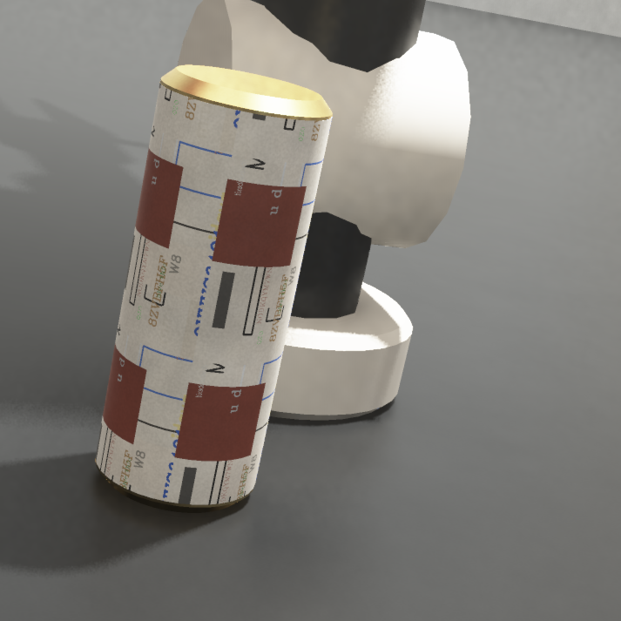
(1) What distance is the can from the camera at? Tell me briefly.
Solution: Around 39.1 cm.
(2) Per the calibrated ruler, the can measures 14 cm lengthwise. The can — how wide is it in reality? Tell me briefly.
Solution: 5.2 cm
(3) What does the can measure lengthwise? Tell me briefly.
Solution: 14 cm, as you mentioned.
